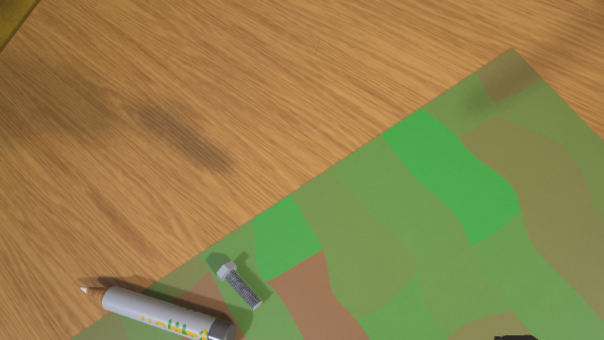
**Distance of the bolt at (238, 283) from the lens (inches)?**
9.6

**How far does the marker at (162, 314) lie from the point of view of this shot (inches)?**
9.8

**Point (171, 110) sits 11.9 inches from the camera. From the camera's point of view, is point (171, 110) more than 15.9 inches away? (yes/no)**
no

